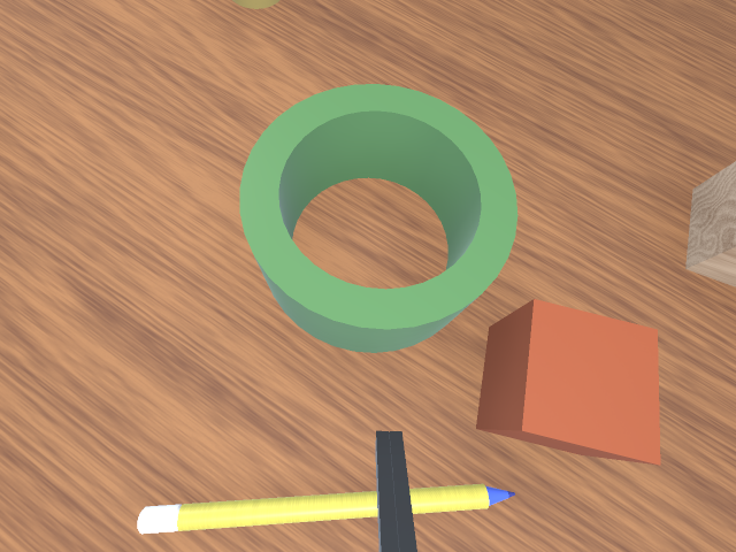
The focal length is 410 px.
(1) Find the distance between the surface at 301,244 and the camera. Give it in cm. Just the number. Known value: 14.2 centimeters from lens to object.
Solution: 14.2
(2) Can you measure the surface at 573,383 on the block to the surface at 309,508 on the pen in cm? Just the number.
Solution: 7.6
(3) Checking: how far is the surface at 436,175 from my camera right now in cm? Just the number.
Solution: 13.6
